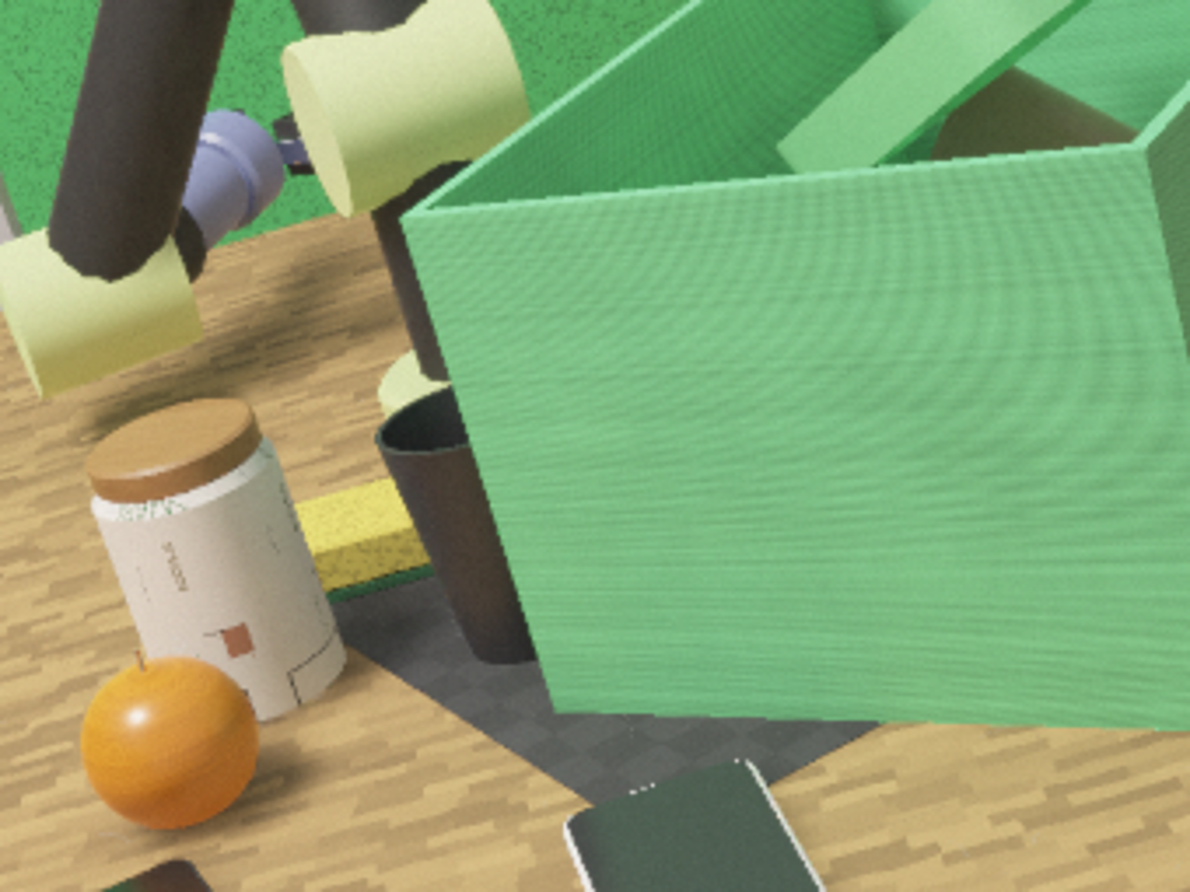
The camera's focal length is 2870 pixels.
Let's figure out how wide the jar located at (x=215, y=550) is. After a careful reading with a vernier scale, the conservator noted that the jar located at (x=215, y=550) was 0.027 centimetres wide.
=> I think there's been a mix-up: it looks like 7.9 centimetres, not 0.027 centimetres.
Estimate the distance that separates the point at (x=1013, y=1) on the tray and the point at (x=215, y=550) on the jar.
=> 39.6 centimetres
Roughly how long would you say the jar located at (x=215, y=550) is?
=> 14.3 centimetres
